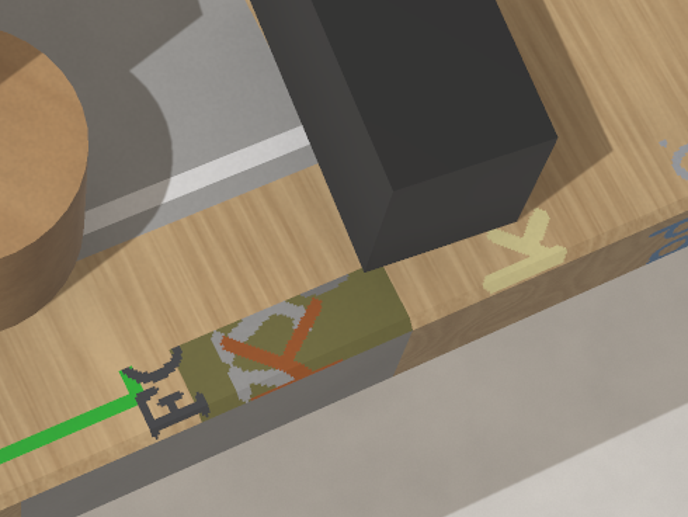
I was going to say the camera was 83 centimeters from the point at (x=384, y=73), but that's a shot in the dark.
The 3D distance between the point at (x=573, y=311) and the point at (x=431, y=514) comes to 12.1 centimeters.
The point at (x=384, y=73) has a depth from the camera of 39.9 centimeters.
